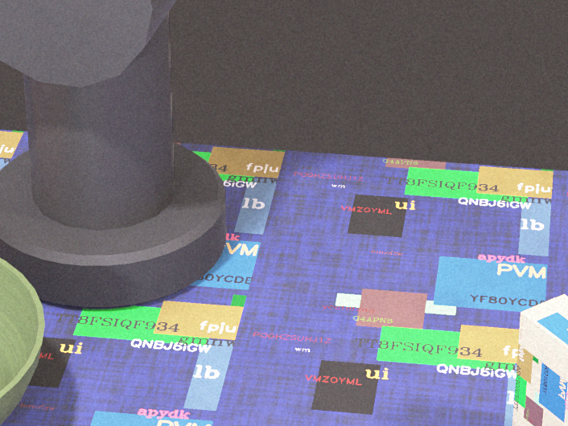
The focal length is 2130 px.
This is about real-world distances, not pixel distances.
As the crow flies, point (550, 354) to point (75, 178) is 287 mm.
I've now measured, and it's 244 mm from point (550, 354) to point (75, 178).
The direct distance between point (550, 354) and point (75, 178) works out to 244 mm.
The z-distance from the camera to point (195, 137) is 2395 mm.
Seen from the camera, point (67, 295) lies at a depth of 972 mm.
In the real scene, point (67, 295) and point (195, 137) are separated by 1428 mm, point to point.
